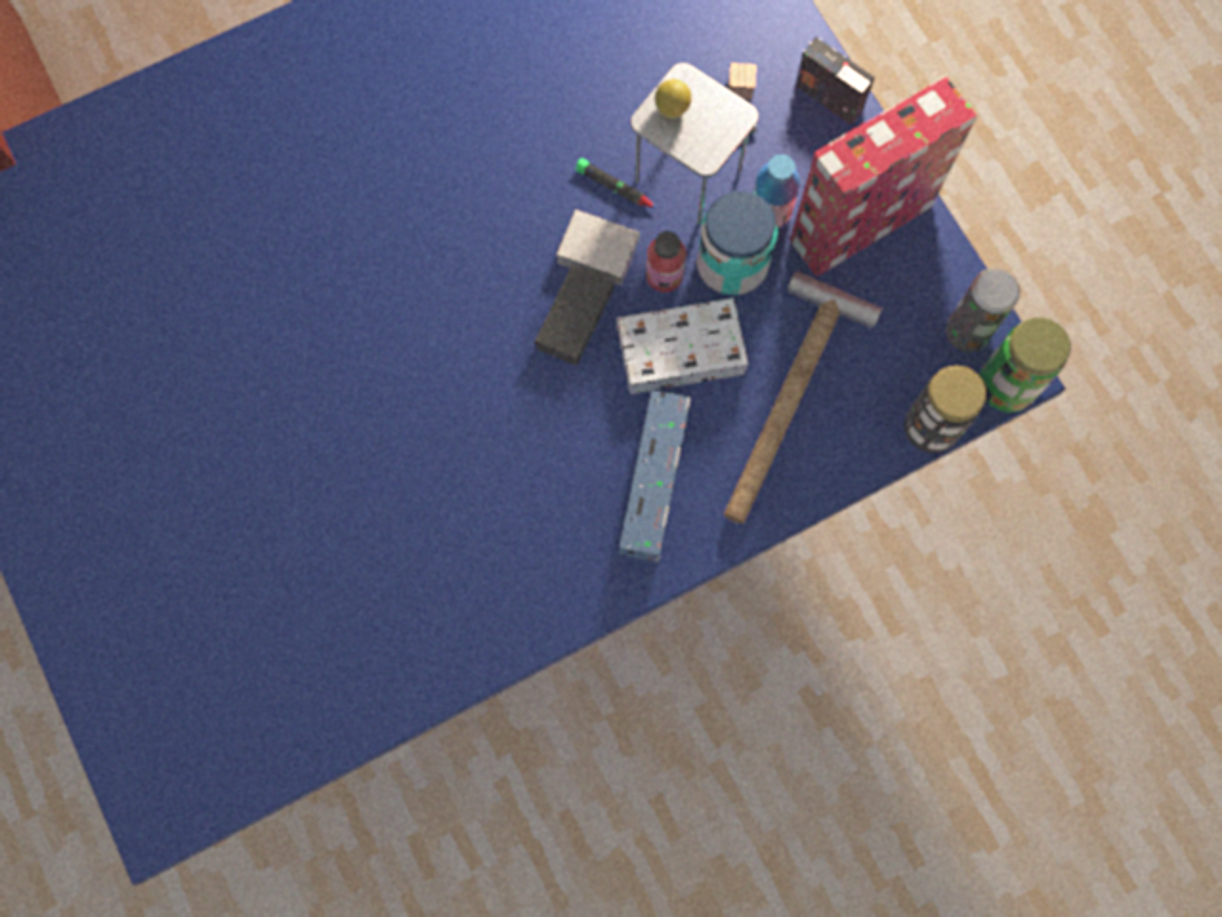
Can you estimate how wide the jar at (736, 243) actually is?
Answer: About 0.3 feet.
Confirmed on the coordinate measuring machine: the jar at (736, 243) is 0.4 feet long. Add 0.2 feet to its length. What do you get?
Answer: 0.6 feet.
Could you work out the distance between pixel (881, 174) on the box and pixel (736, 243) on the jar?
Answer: About 0.6 feet.
